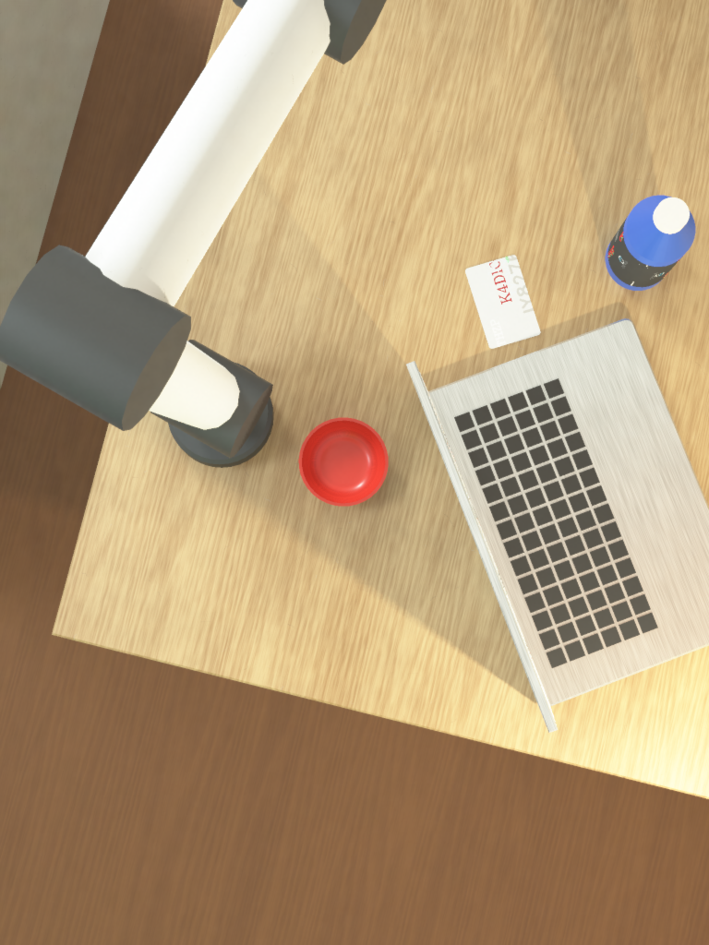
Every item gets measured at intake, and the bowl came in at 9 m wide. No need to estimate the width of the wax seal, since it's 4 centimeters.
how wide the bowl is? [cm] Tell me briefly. Roughly 9 centimeters. The 9 m figure must have the wrong number or unit.
